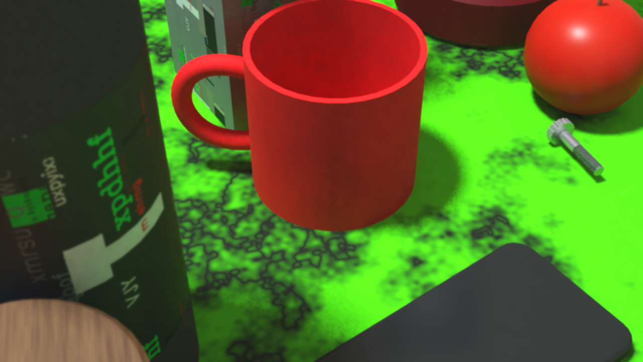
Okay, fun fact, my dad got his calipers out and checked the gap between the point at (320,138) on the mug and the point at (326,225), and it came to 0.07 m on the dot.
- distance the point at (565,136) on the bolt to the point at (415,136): 0.12 m.
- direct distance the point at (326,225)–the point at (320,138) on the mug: 0.07 m.
